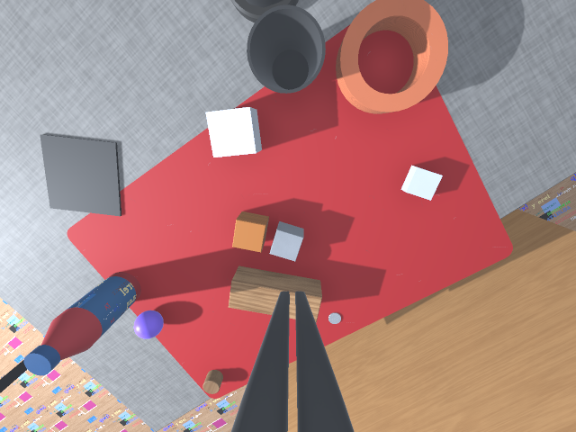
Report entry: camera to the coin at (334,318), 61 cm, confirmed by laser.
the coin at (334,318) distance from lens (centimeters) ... 61
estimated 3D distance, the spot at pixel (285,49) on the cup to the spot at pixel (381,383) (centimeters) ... 94.4
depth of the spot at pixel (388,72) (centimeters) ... 47.5
